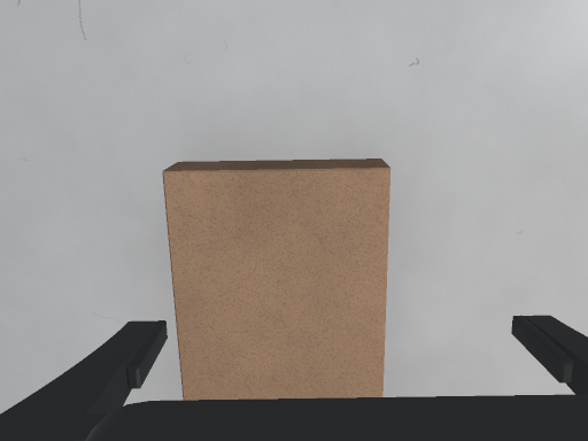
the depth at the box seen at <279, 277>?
approx. 220 millimetres
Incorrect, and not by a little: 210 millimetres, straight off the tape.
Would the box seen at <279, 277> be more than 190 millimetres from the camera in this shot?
yes
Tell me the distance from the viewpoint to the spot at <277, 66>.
approx. 213 millimetres
